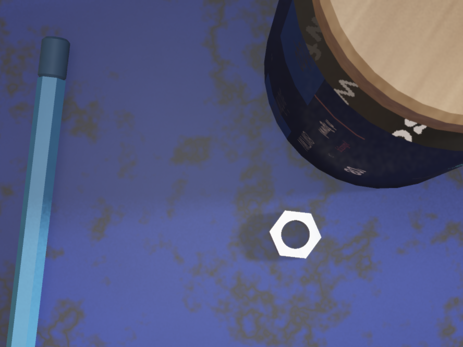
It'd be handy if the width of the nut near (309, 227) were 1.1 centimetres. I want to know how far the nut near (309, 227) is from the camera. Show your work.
Real size: about 1.9 cm
Edge pixels: (269, 231), (321, 237)
Size in the image = sqrt((321 - 269)^2 + (237 - 231)^2) = 52 px
Focal length: about 1050 px
Distance from the camera = focal length * real size / size in the image = 1050 * 1.9 / 52 = 38.4 cm
